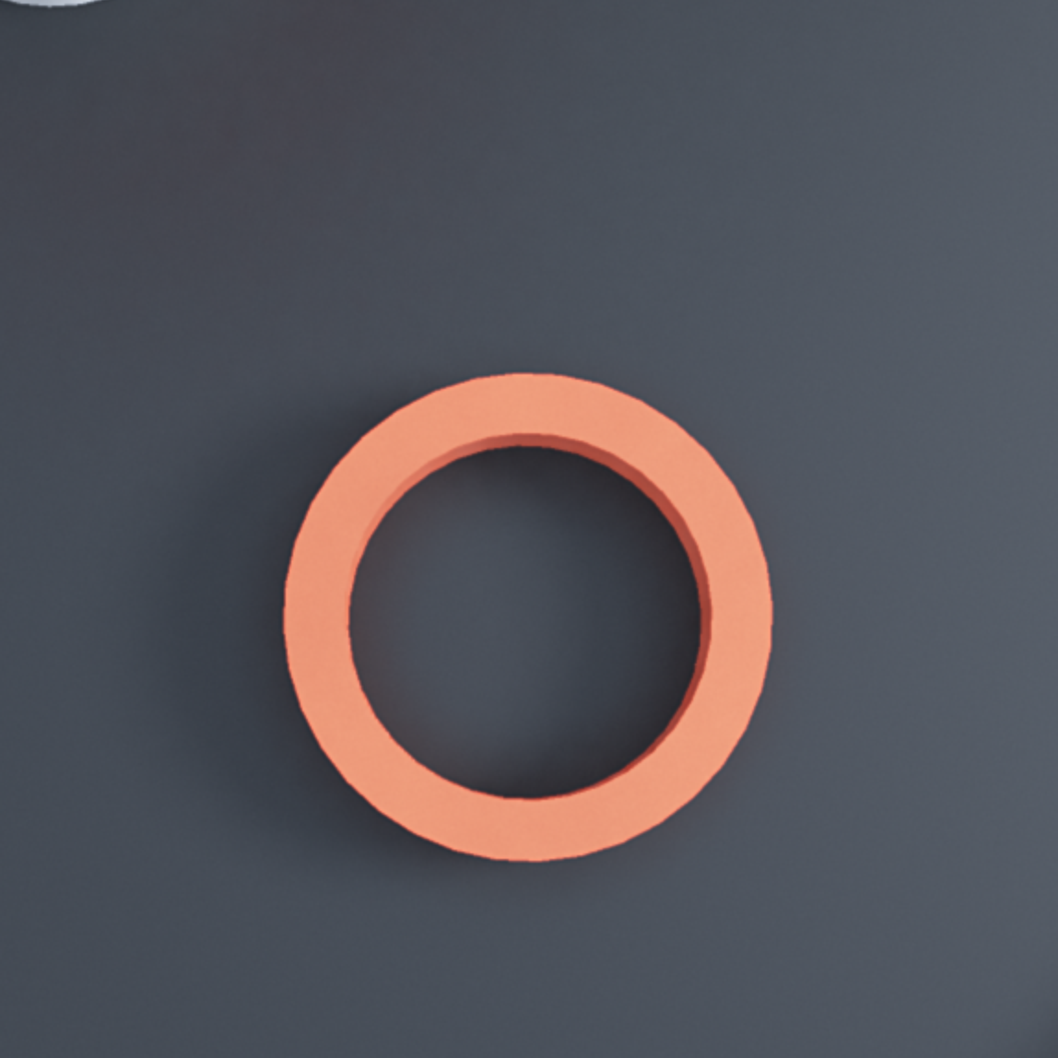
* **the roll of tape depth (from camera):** 57 centimeters.
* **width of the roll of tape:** 10 centimeters.
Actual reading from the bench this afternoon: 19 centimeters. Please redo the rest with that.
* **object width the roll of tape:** 19 centimeters.
